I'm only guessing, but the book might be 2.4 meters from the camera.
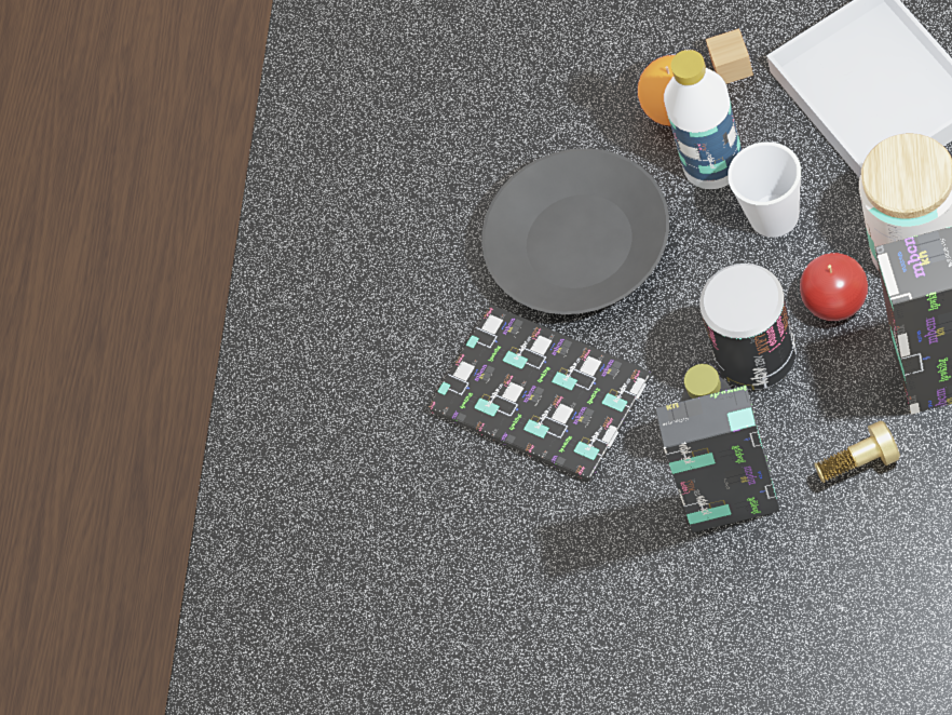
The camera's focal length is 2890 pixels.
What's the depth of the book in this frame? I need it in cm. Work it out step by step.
True size ~ 11.8 cm
Endpoints: (514, 449), (564, 336)
Apparent size = sqrt((564 - 514)**2 + (449 - 336)**2) = 124 px
Depth = focal length * true size / apparent size = 2890 * 11.8 / 124 = 275.0 cm
